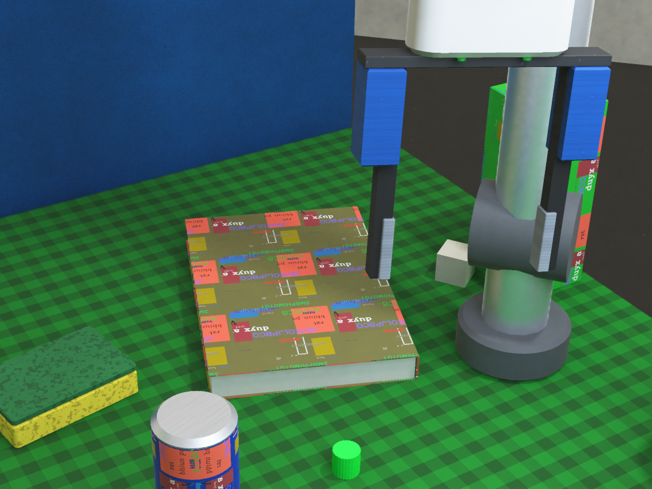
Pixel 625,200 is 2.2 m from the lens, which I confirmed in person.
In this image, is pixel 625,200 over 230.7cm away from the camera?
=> no
